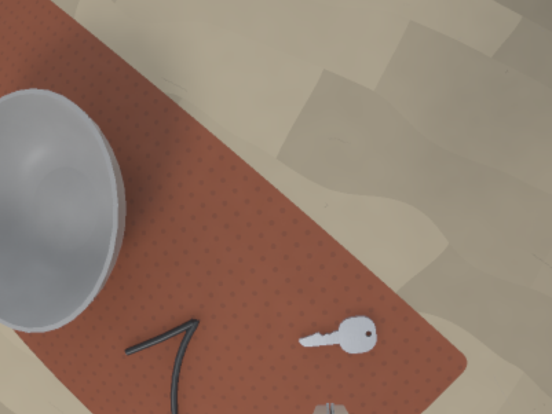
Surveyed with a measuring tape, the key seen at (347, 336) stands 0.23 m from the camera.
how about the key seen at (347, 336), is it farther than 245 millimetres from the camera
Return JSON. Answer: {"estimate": false}
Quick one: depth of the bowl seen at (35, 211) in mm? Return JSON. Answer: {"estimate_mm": 260}
